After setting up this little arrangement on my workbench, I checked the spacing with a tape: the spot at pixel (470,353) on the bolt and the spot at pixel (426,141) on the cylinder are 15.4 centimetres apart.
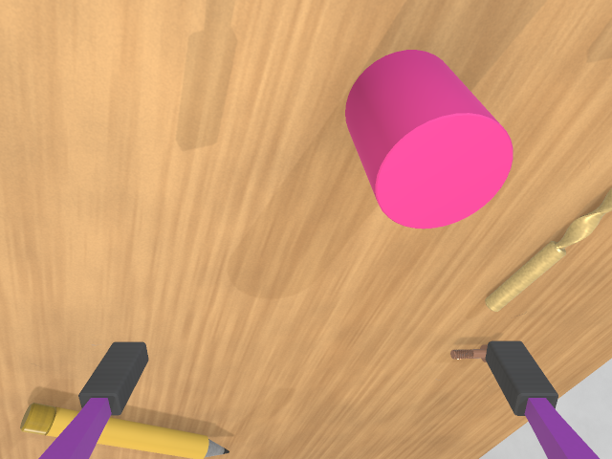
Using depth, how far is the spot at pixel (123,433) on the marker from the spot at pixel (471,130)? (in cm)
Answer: 20.8
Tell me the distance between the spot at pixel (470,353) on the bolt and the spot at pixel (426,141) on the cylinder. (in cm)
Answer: 15.4
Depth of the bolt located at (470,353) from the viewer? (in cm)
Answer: 21.5
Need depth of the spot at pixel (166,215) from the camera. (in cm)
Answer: 14
